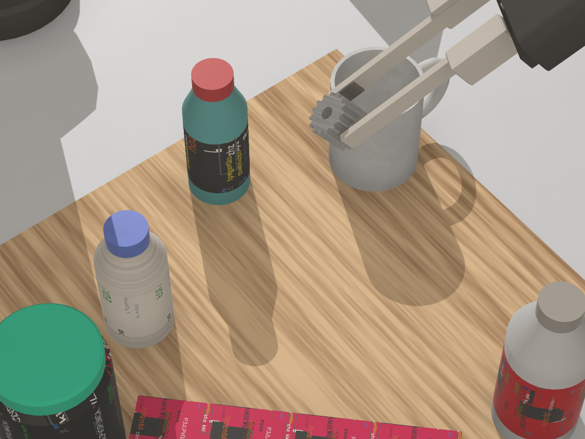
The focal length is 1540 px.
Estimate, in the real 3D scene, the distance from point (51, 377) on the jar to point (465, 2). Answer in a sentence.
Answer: The vector from point (51, 377) on the jar to point (465, 2) has a length of 0.334 meters.
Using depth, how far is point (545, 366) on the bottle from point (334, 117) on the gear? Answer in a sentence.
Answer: A straight line from point (545, 366) on the bottle to point (334, 117) on the gear would be 0.208 meters long.
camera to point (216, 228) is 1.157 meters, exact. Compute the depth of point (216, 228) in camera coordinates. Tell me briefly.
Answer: Point (216, 228) sits 1.157 meters from the camera.
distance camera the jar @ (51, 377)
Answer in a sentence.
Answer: The distance between the lens and the jar @ (51, 377) is 0.936 meters.
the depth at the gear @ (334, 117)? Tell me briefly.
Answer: The gear @ (334, 117) is at a depth of 0.919 meters.
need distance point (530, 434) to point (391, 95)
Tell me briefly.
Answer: The distance from point (530, 434) to point (391, 95) is 0.296 meters.
